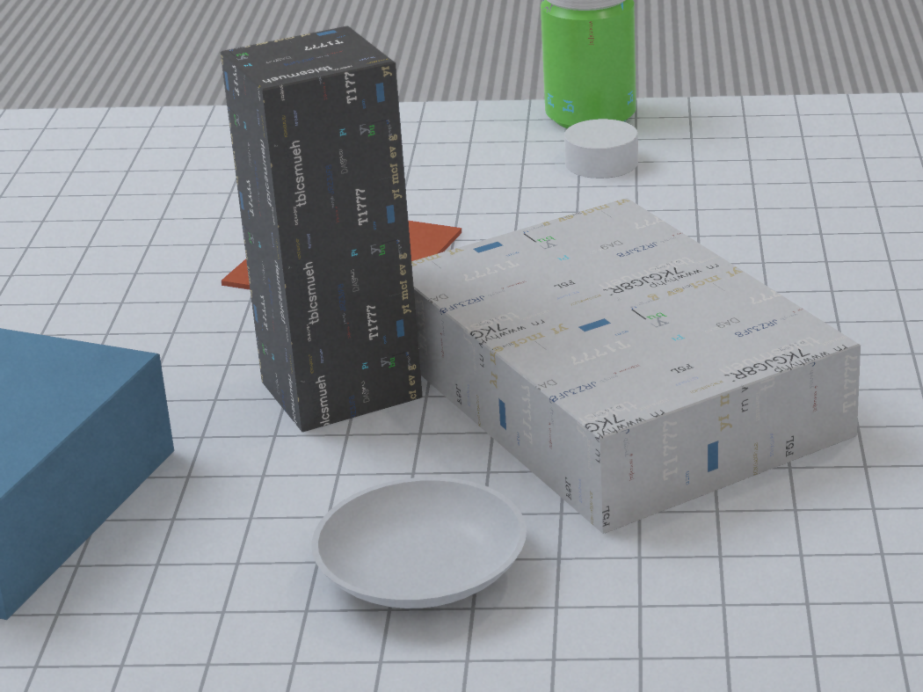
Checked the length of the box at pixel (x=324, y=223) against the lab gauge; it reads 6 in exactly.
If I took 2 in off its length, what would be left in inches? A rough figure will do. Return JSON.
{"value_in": 4}
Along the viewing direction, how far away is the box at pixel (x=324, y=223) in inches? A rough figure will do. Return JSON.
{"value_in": 30}
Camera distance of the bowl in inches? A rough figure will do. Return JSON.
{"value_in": 28}
